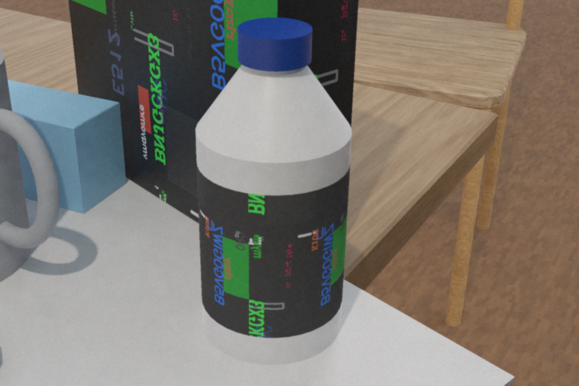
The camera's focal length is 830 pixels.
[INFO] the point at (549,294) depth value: 163 cm
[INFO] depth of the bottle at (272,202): 33 cm
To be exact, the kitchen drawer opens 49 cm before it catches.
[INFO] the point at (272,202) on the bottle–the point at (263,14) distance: 10 cm
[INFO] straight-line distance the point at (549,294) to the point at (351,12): 135 cm
